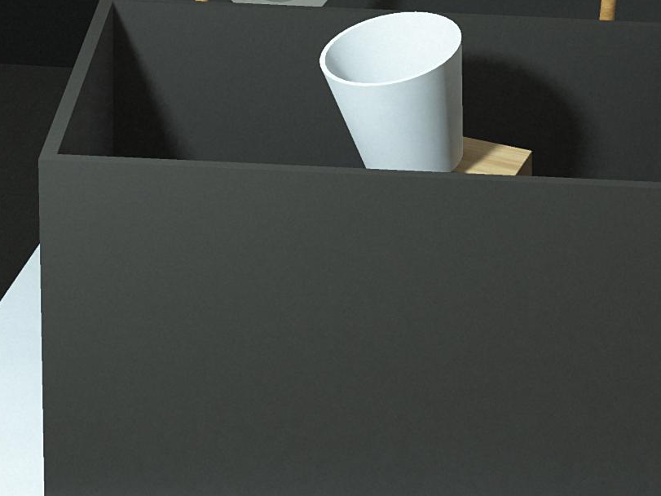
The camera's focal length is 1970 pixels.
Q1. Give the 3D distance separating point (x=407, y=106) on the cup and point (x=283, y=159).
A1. approx. 207 mm

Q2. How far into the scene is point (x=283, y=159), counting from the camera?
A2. approx. 1390 mm

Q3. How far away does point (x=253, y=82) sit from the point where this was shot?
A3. approx. 1366 mm

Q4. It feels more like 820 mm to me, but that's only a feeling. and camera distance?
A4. approx. 1366 mm

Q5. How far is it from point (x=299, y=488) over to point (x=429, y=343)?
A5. approx. 122 mm

